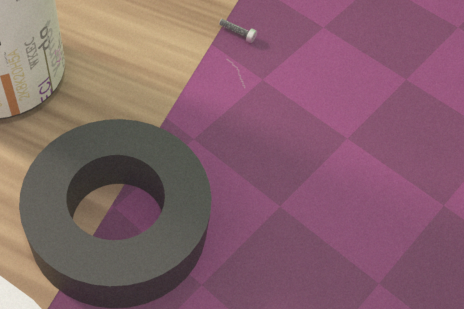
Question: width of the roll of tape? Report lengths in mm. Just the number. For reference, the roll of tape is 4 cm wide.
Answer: 40

